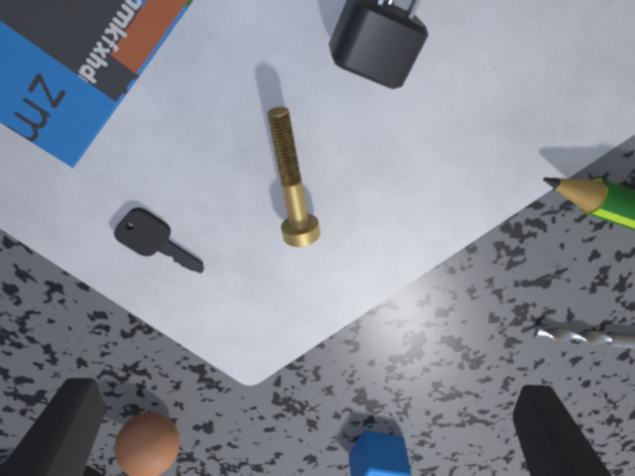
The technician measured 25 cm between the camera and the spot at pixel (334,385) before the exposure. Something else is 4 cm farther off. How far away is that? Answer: 29 cm
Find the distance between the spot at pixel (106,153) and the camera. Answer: 18 cm
